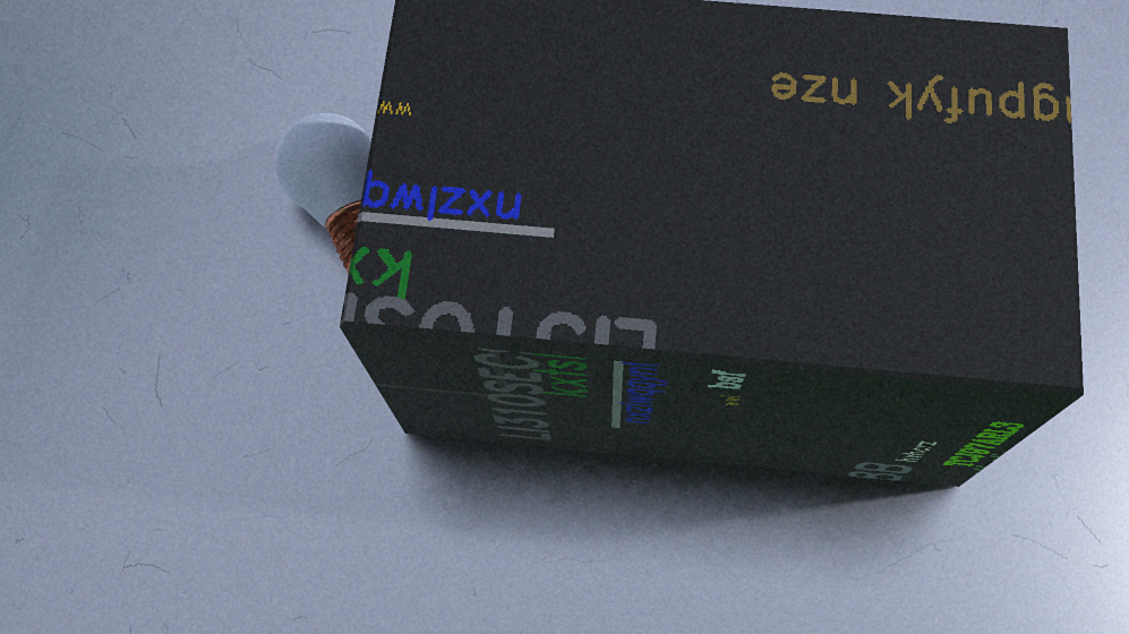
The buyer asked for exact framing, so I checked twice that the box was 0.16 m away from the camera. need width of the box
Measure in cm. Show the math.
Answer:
Distance = 16.0 cm (from the question)
Edges: (360, 207), (1077, 262)
Size in the image = √((1077 - 360)² + (262 - 207)²) = 719 px
Focal length ≈ 1360 px
Actual size = distance · size in the image / focal length = 16.0 · 719 / 1360 = 8.5 cm
